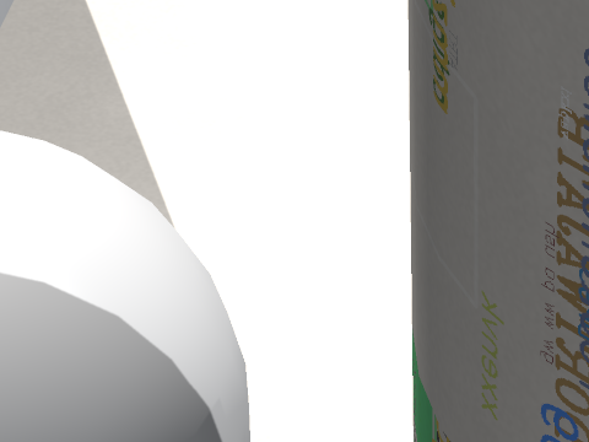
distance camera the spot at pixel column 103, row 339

approx. 521 millimetres

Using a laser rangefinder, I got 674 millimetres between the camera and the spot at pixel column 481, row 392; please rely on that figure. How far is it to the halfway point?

337 millimetres

